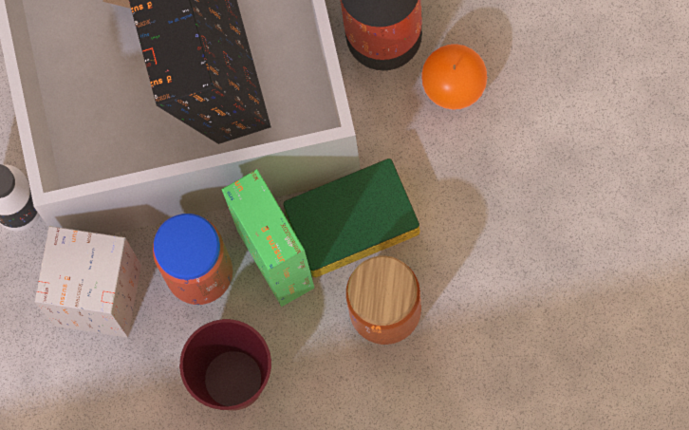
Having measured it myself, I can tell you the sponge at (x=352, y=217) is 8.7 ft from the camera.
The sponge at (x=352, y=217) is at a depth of 8.7 ft.
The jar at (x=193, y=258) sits 8.4 ft from the camera.
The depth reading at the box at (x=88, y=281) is 8.4 ft.
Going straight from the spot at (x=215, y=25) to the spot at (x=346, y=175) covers 0.8 ft.
